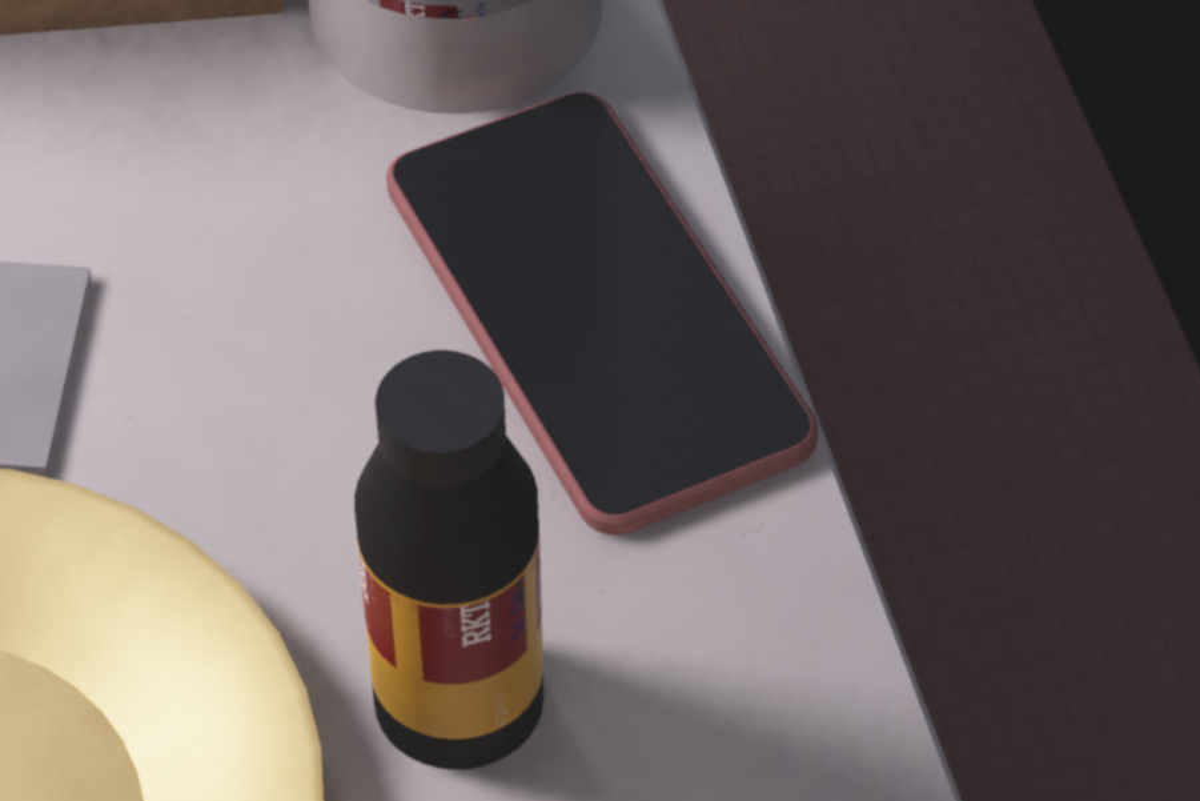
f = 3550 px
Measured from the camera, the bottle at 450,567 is 83.8 centimeters away.
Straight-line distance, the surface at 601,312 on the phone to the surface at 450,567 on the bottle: 16.8 centimeters.
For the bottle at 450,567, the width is 4.3 centimeters.
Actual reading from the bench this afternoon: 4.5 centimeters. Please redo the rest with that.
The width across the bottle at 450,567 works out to 4.5 centimeters.
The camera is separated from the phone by 103.1 centimeters.
